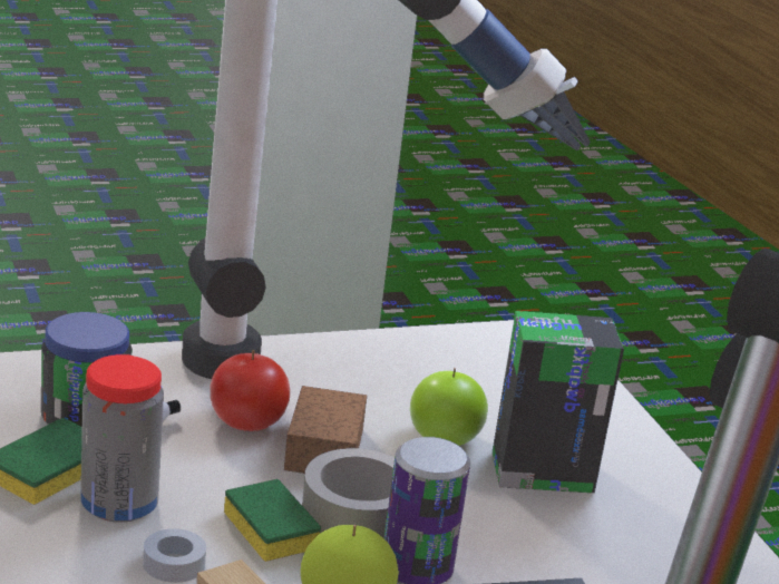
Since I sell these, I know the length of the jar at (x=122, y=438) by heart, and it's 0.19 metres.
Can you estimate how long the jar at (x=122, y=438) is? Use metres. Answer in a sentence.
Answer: The overall length of the jar at (x=122, y=438) works out to 0.19 metres.
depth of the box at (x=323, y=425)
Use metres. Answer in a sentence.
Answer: Relative to the camera, the box at (x=323, y=425) sits at a depth of 2.02 metres.
